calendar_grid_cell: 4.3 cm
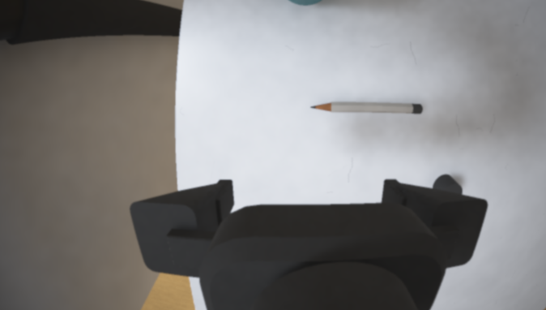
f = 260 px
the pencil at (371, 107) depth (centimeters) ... 22.1
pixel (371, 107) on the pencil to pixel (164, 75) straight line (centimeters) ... 77.2
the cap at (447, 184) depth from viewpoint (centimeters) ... 23
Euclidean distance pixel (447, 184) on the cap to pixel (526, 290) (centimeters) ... 48.8
